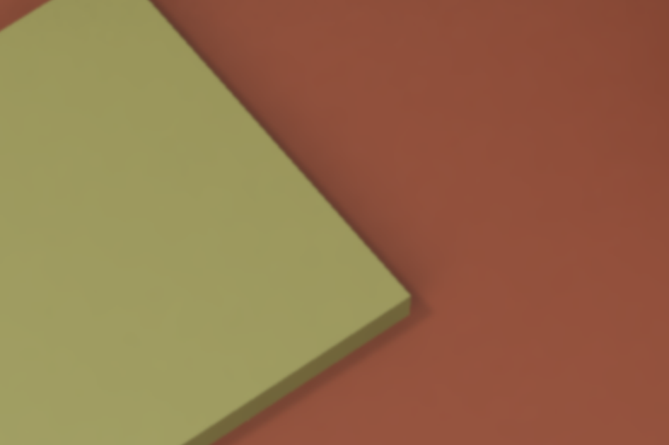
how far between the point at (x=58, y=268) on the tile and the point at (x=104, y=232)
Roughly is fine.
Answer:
~0.01 metres
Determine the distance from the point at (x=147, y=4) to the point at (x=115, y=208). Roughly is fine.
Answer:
~0.04 metres
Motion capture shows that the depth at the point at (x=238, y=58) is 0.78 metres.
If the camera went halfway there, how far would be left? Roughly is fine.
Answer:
0.39 metres
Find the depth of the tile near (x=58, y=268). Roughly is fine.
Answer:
~0.76 metres
